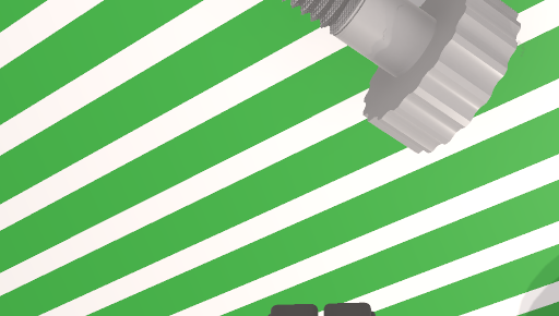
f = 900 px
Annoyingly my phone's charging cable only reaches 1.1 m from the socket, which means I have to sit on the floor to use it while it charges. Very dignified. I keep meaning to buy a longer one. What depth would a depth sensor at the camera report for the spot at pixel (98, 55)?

Looks like 0.239 m.

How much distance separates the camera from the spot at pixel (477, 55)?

About 0.18 m from the camera.

